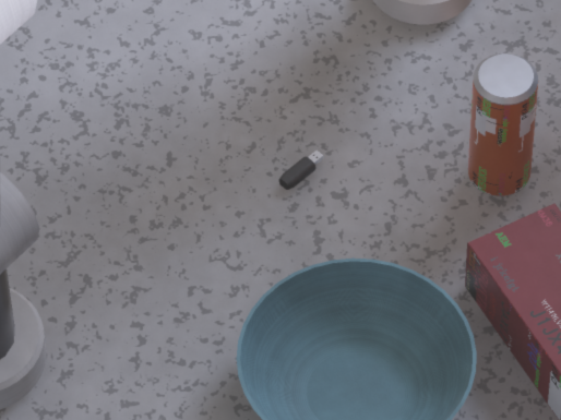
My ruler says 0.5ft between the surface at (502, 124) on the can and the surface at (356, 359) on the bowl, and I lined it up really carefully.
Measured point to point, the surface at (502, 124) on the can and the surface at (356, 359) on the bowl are 0.5ft apart.
